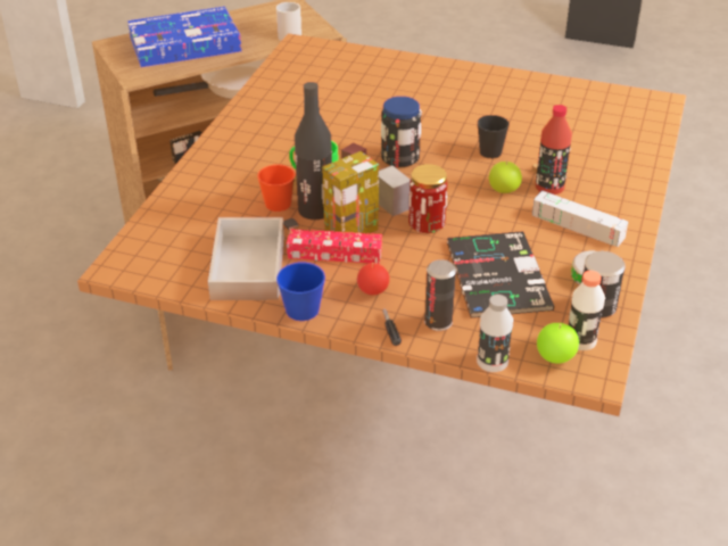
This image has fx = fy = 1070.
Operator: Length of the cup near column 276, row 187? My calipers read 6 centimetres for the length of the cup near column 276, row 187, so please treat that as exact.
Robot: It's 6 centimetres long.
